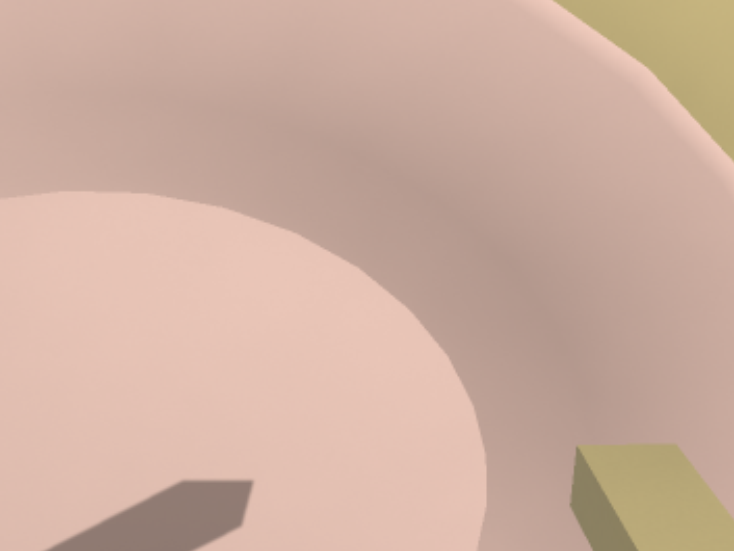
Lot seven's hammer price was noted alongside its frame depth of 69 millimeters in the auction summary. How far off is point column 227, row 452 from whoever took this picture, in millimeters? 173
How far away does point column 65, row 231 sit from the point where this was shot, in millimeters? 145
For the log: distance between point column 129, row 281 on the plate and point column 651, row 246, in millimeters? 81
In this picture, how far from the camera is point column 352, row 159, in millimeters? 140
